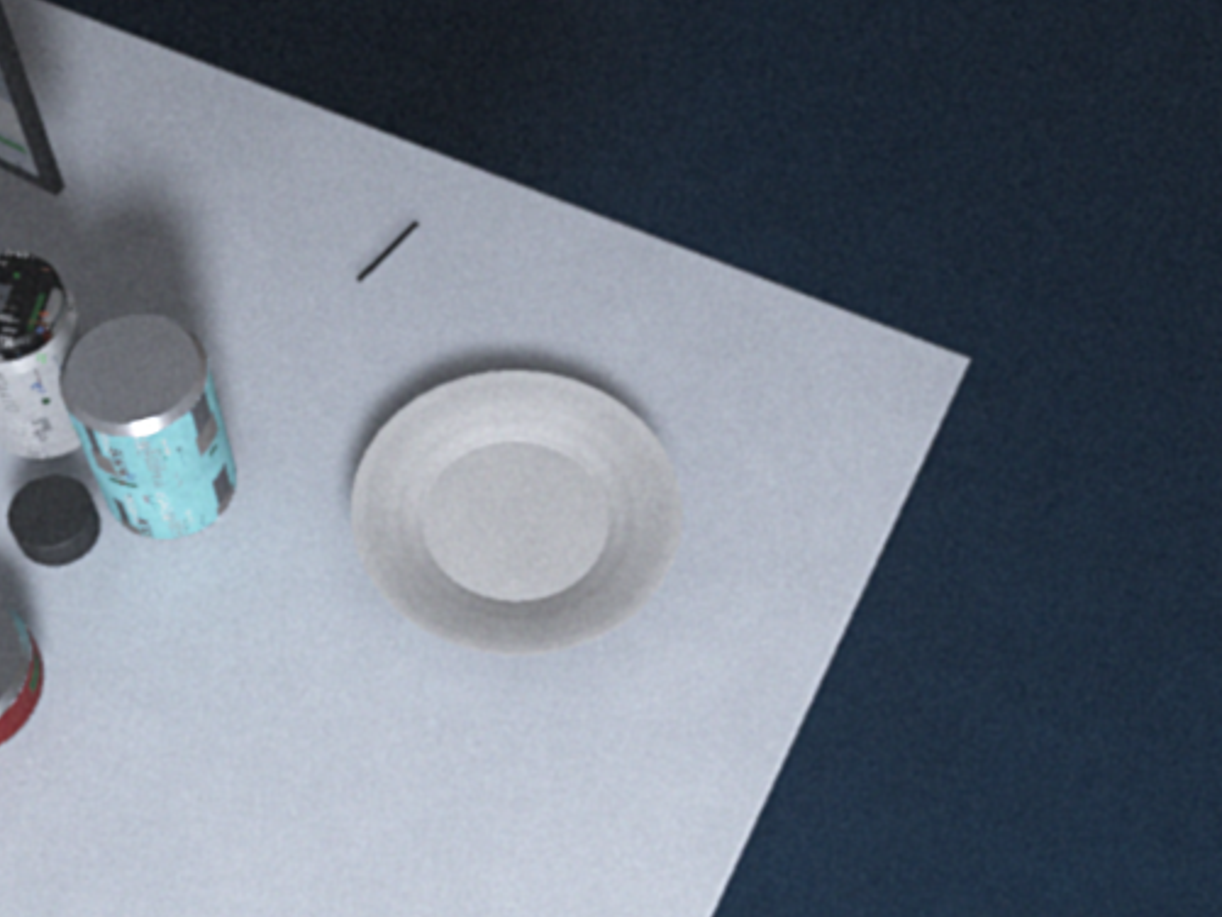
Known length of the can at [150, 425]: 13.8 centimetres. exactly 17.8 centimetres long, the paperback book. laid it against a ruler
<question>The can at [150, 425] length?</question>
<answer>13.8 centimetres</answer>
